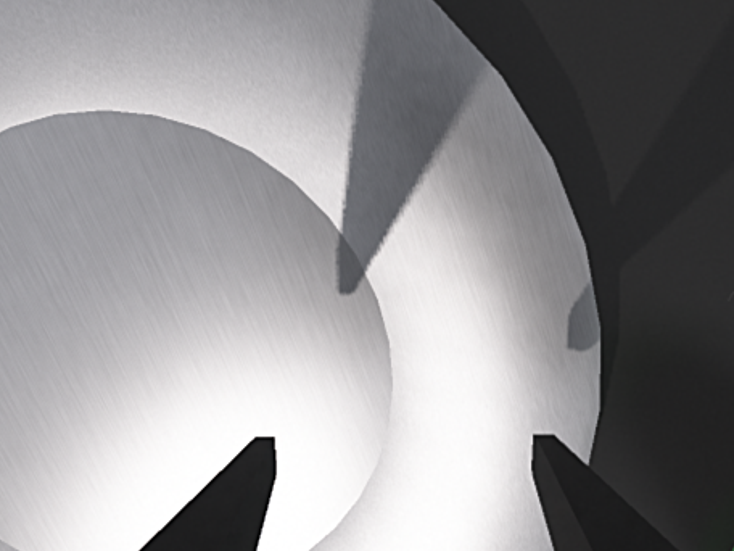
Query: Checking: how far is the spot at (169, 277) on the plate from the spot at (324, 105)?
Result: roughly 6.6 centimeters
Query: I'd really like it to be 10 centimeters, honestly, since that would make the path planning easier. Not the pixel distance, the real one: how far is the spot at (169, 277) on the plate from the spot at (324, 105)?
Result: approx 6.6 centimeters
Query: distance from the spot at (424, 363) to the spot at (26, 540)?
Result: Around 14.3 centimeters.
